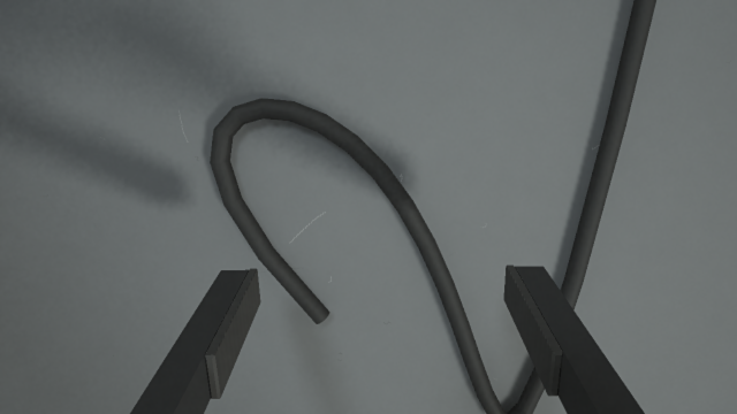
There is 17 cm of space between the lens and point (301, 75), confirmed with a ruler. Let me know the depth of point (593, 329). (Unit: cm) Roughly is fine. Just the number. 20
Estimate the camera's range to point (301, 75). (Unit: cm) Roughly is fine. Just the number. 17
